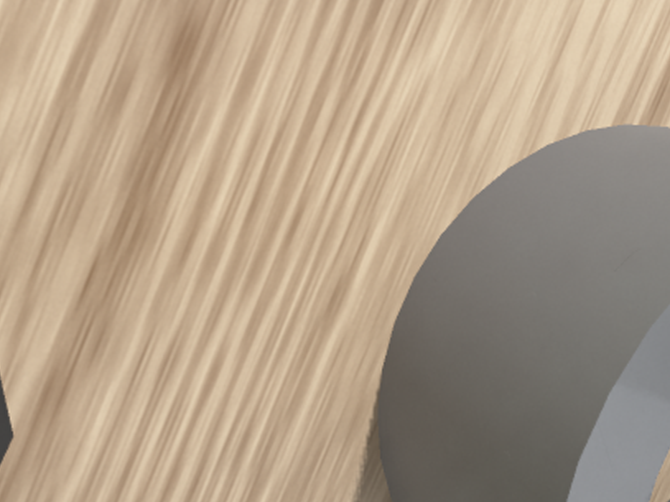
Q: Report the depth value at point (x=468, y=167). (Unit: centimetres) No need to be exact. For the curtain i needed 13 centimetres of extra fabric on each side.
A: 13
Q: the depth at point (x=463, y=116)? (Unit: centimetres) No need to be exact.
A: 13
